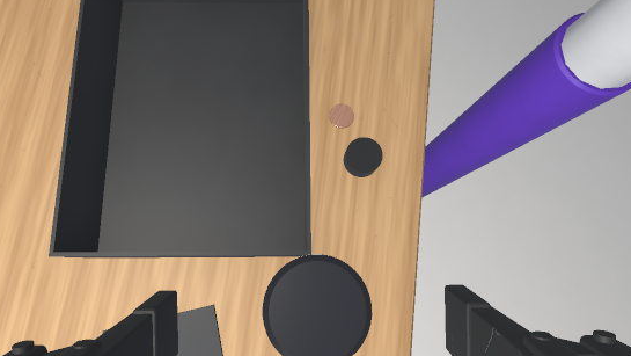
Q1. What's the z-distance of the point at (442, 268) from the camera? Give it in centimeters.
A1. The distance between the lens and the point at (442, 268) is 116 cm.

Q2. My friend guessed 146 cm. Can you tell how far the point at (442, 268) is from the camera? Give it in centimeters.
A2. The point at (442, 268) sits 116 cm from the camera.

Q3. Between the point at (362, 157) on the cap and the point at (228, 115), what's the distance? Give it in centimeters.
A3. The point at (362, 157) on the cap and the point at (228, 115) are 13 cm apart.

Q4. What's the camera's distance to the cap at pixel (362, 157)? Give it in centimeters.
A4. The camera depth at the cap at pixel (362, 157) is 37 cm.

